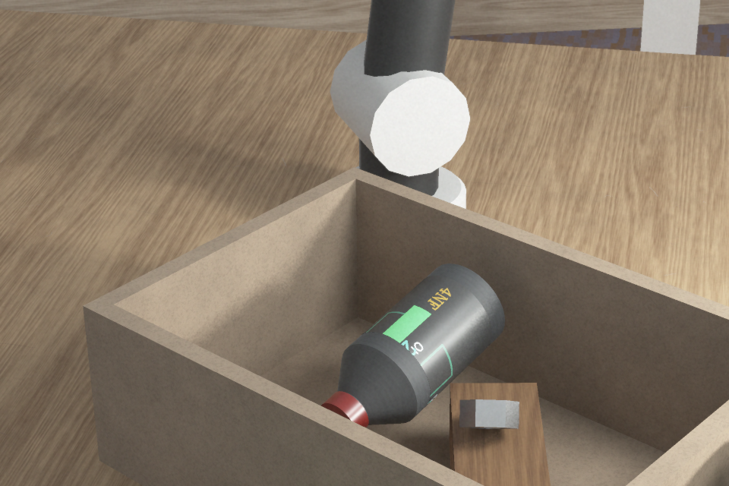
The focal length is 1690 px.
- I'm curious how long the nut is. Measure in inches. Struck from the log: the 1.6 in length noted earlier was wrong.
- Around 1.4 in
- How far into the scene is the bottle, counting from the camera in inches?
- Around 42.4 in
